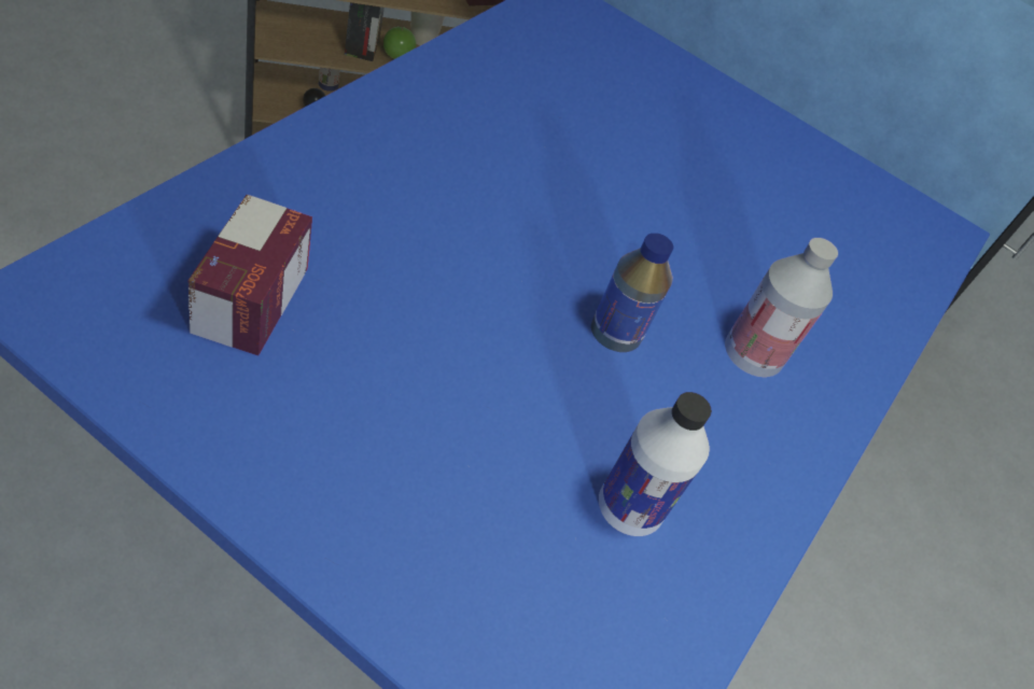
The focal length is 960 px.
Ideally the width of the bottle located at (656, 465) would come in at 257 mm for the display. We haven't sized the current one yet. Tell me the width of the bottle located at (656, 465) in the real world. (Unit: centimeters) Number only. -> 6.2
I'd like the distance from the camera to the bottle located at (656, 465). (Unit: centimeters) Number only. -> 80.2
